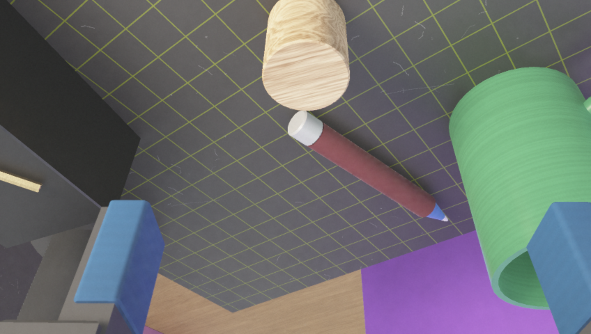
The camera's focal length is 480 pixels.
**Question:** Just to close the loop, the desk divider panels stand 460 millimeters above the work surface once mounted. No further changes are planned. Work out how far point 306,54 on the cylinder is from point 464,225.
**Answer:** 223 millimeters.

